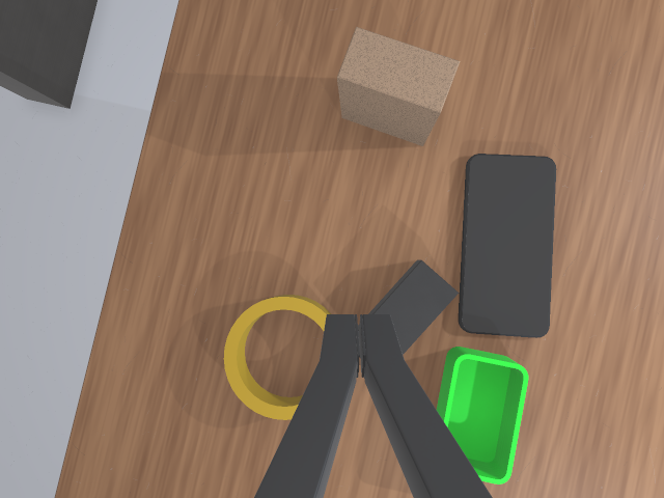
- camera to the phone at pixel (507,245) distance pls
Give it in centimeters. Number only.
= 34.6
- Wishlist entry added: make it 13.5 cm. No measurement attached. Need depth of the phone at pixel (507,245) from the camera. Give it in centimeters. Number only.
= 34.6
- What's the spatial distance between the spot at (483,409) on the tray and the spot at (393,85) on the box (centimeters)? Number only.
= 26
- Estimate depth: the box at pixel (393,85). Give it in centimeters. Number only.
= 28.3
